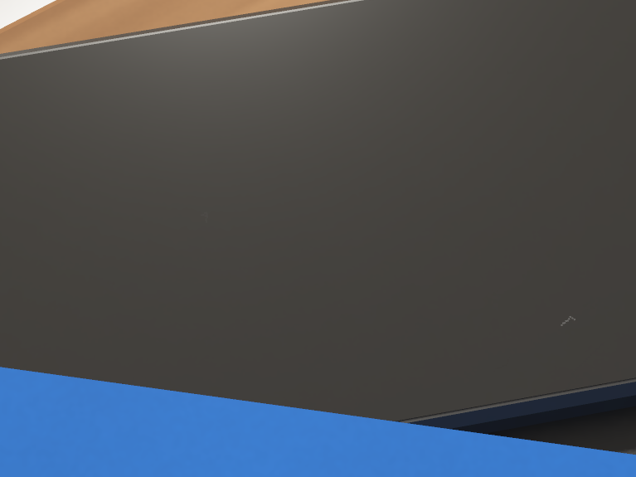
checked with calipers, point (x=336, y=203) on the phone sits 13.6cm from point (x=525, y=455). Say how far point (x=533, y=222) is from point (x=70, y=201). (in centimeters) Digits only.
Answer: 6.9
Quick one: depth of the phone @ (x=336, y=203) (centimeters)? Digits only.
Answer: 30.6
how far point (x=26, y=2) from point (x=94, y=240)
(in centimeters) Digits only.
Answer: 89.1
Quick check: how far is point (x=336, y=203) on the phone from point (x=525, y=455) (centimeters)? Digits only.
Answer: 13.6
